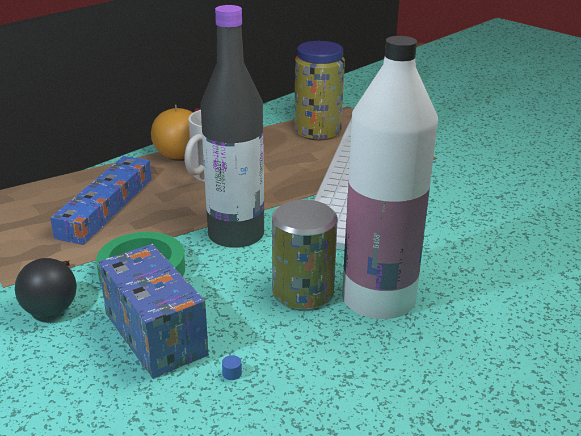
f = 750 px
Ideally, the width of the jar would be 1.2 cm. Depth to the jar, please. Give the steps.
Actual span ≈ 7.8 cm
Edge pixels: (295, 90), (343, 91)
Span in the image = √((343 - 295)² + (91 - 90)²) = 48 px
Distance from the camera = focal length · actual span / span in the image = 750 · 7.8 / 48 = 121.9 cm
